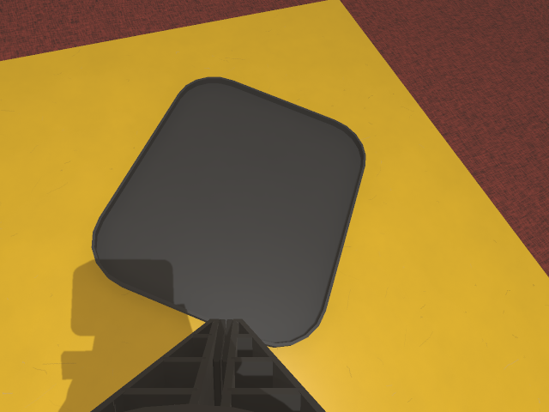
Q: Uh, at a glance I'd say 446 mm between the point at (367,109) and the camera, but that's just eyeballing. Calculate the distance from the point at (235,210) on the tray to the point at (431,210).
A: about 238 mm
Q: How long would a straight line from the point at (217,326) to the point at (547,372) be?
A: about 426 mm
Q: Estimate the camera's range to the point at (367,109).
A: about 513 mm
